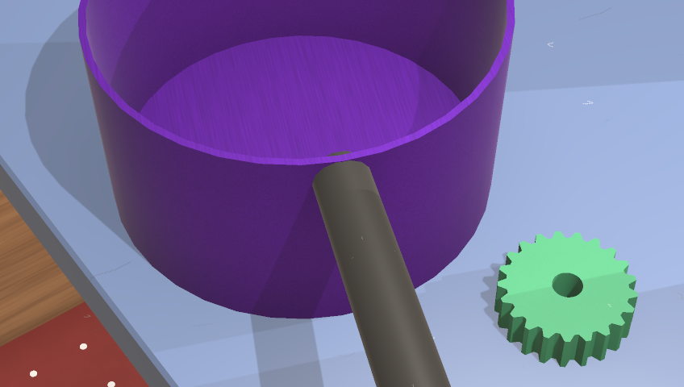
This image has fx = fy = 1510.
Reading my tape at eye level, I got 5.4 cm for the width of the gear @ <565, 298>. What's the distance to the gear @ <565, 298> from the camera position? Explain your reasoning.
True size = 5.4 cm (as stated)
Edge pixels: (497, 285), (633, 312)
Apparent size = sqrt((633 - 497)**2 + (312 - 285)**2) = 139 px
Distance from the camera = focal length * true size / apparent size = 1510 * 5.4 / 139 = 58.7 cm
